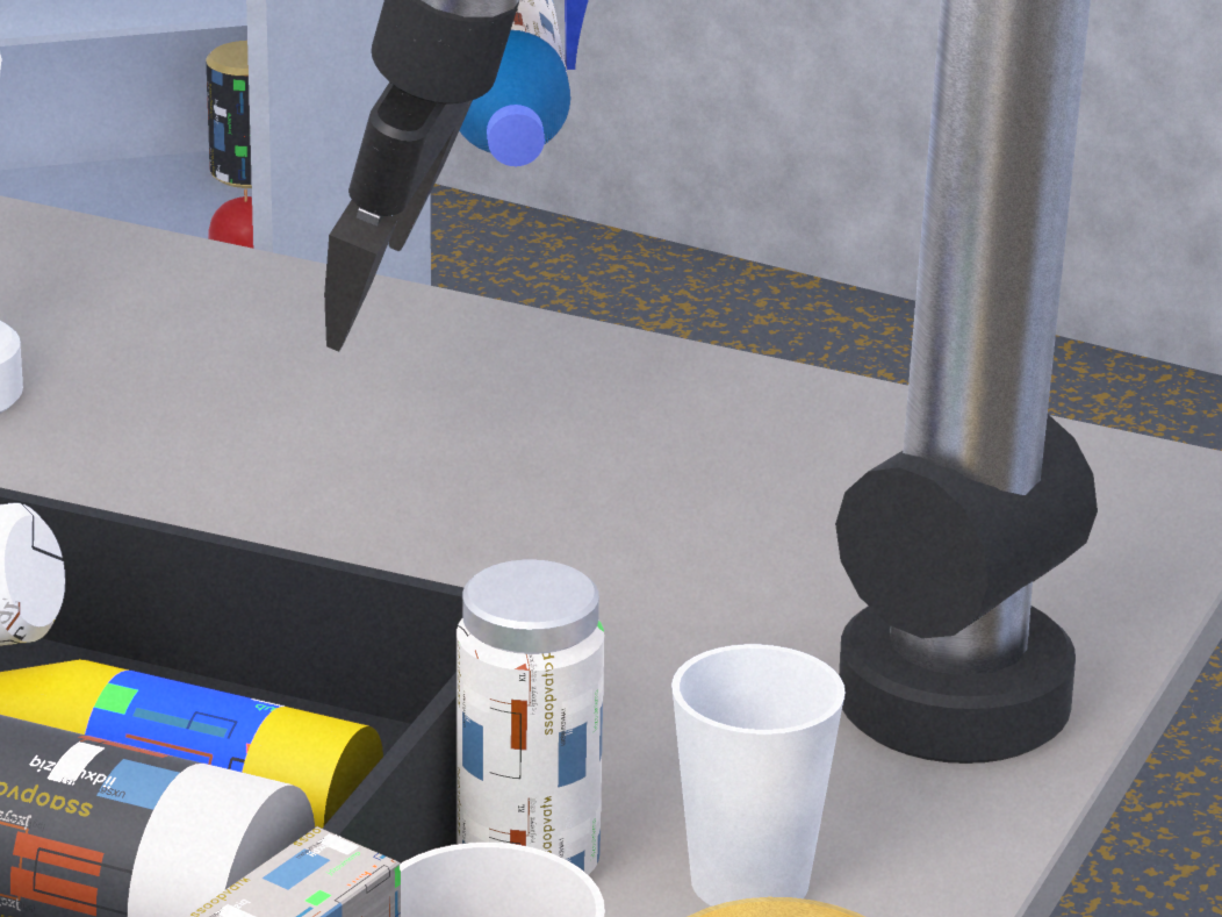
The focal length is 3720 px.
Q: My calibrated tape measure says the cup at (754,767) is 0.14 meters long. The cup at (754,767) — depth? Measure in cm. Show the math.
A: Real size = 14.0 cm (as stated)
Edges: (754, 646), (776, 896)
Size in the image = sqrt((776 - 754)**2 + (896 - 646)**2) = 251 px
Depth = focal length * real size / size in the image = 3720 * 14.0 / 251 = 207.5 cm
